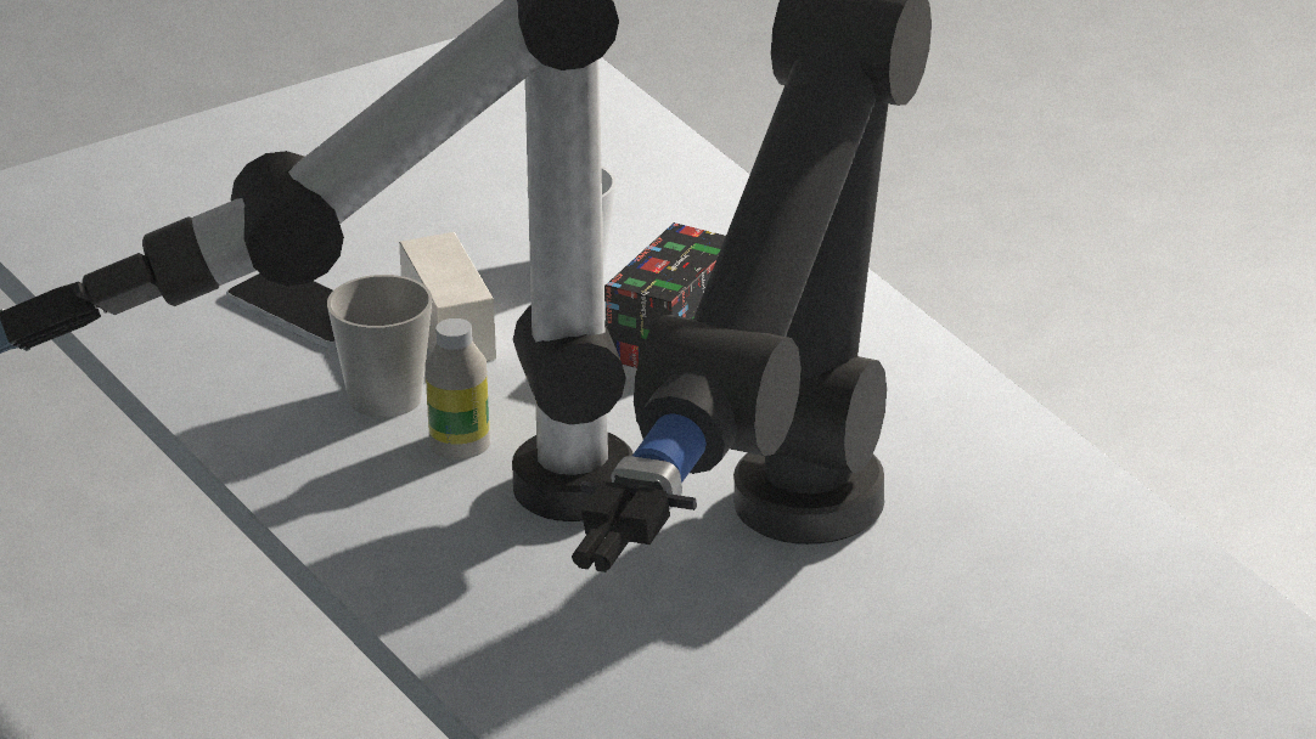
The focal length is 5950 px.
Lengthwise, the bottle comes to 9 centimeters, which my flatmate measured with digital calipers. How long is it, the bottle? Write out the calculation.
Actual span: about 9.0 cm, as given
There's nothing to calculate: the length is 9.0 cm.
